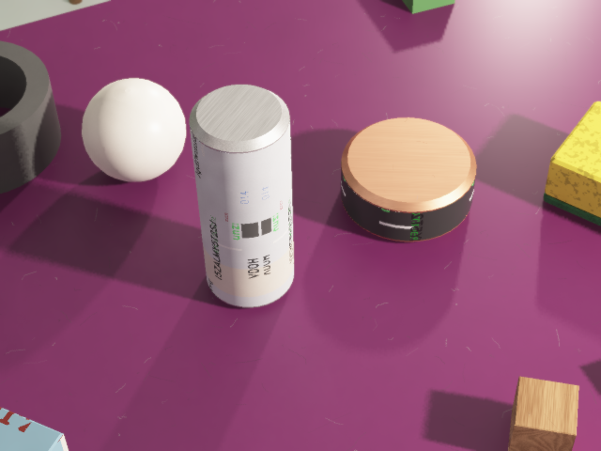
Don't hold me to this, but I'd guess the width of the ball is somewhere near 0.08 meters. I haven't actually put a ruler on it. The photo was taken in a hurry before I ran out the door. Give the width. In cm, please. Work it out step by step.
Depth: about 73.0 cm
Edge pixels: (97, 93), (170, 167)
Size in the image = sqrt((170 - 97)^2 + (167 - 93)^2) = 104 px
Focal length: about 1150 px
Real size = depth * size in the image / focal length = 73.0 * 104 / 1150 = 6.6 cm
